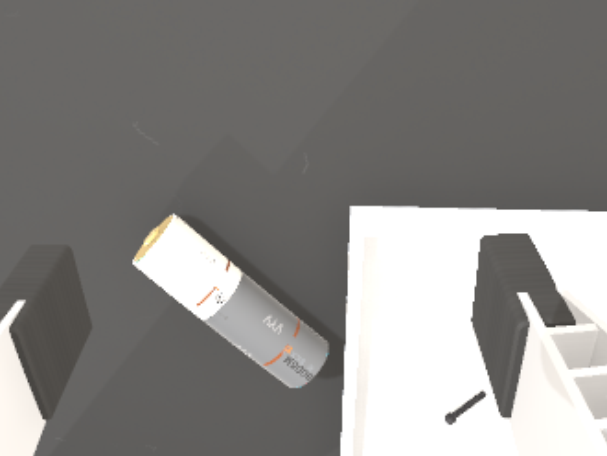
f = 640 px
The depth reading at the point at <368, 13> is 17.1 centimeters.
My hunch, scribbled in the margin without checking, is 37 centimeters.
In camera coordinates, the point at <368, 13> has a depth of 17.1 centimeters.
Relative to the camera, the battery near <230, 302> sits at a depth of 20.1 centimeters.
